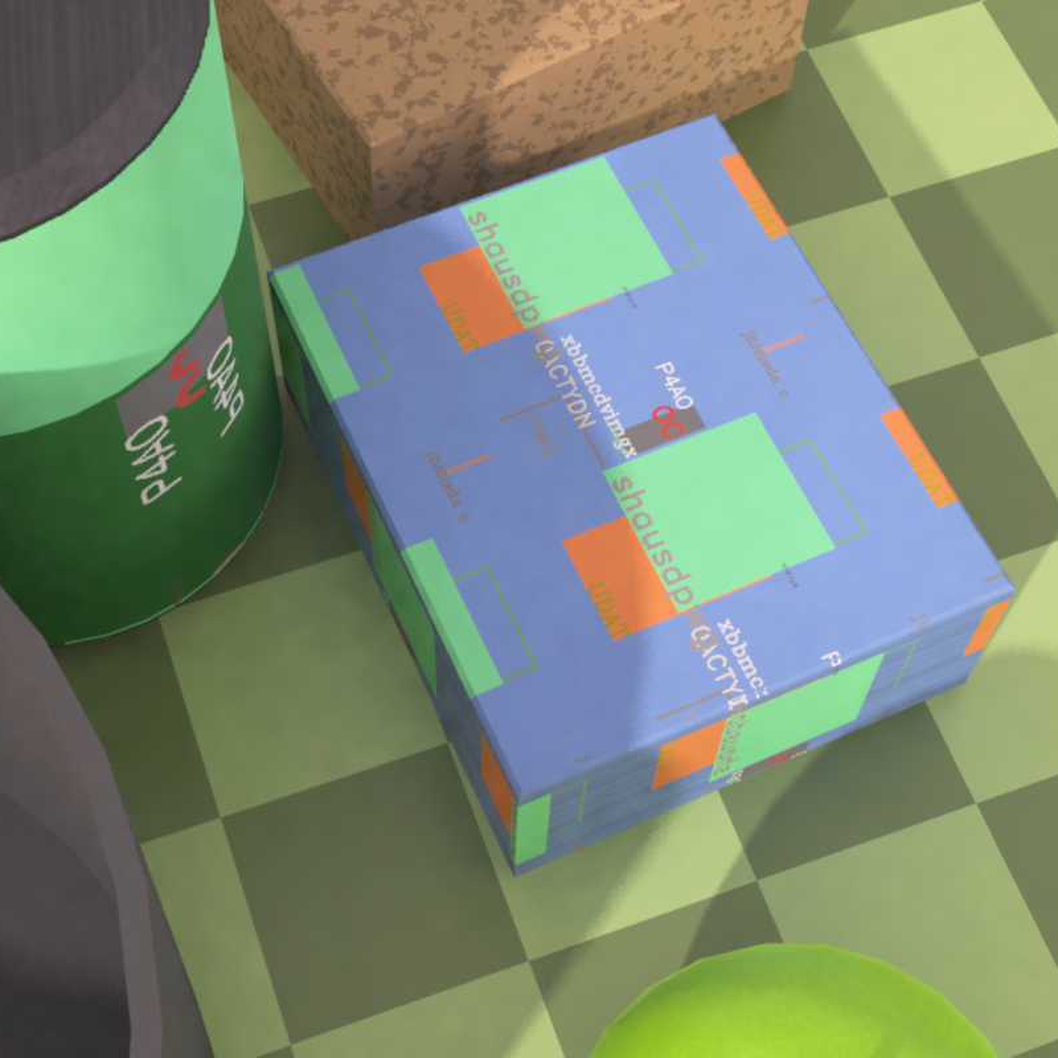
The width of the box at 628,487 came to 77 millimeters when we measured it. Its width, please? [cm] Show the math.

Physical size ~ 7.7 cm (your figure)
There's nothing to calculate: the width is 7.7 cm.
